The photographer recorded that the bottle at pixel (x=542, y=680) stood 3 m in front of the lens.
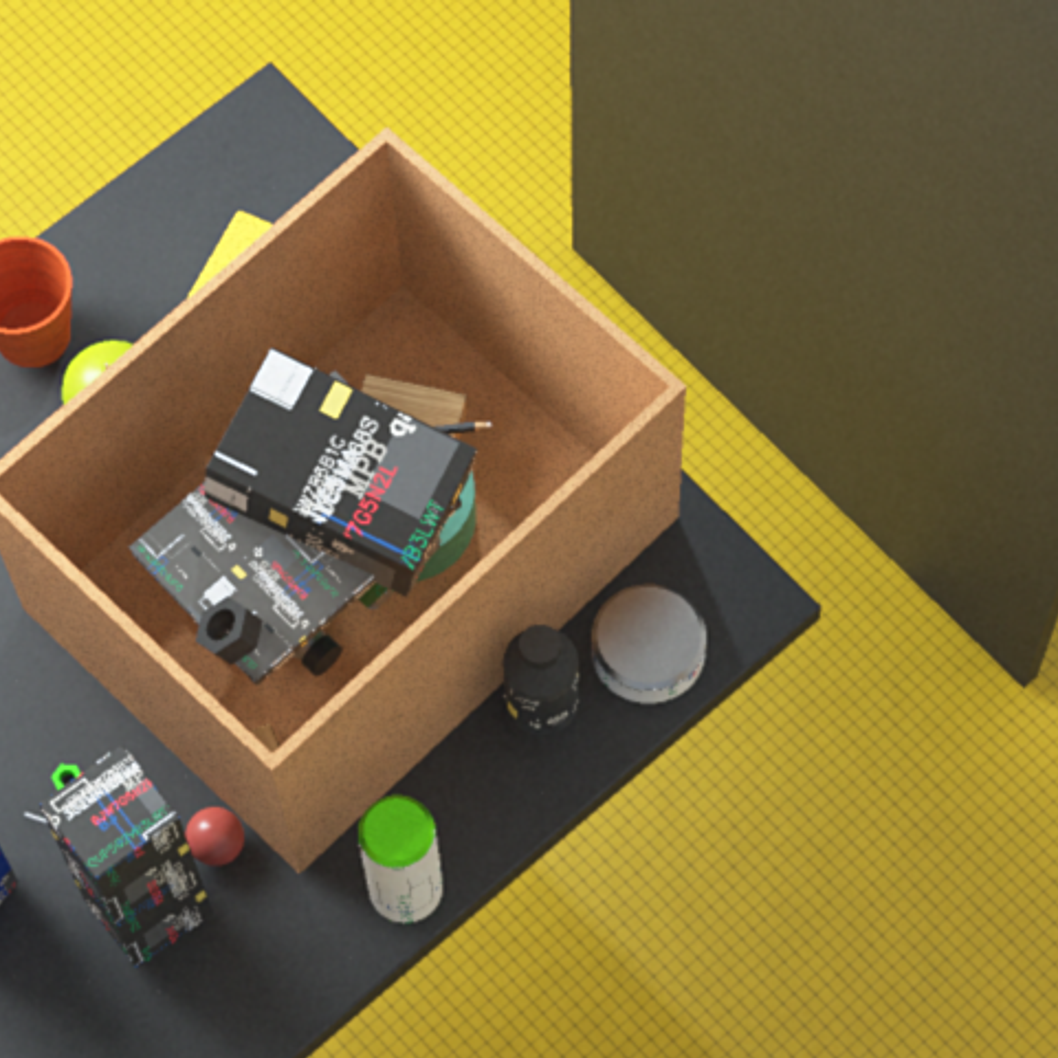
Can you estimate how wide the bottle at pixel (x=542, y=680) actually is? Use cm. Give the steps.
Distance ≈ 300.0 cm (from the question)
Edges: (504, 679), (577, 679)
Size in the image = 577 − 504 = 73 px
Focal length ≈ 3210 px
Real size = distance × size in the image ÷ focal length = 300.0 × 73 ÷ 3210 = 6.8 cm
